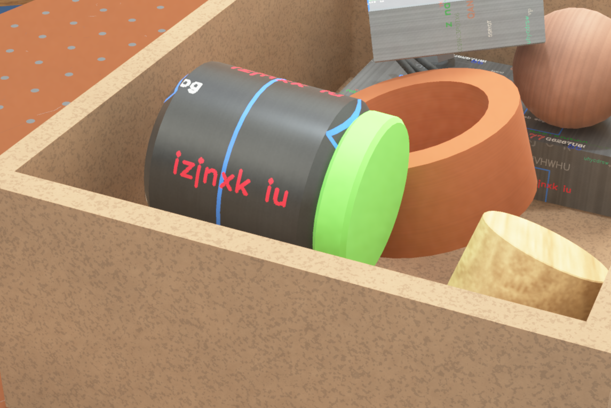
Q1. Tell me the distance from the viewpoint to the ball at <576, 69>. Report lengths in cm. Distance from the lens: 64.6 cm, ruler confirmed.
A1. 64.6 centimeters

